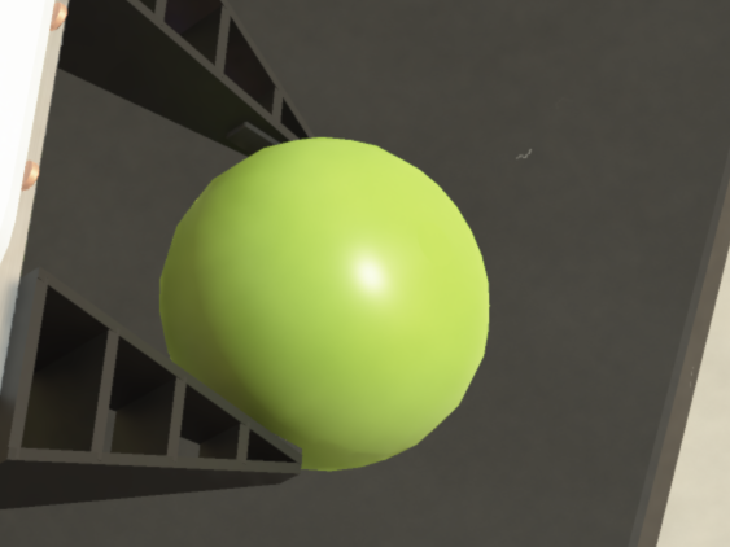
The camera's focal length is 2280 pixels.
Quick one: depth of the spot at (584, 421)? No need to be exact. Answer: Around 0.63 metres.
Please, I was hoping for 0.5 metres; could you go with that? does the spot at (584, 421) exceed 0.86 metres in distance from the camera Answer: No.
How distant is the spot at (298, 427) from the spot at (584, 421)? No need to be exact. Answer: 0.24 metres
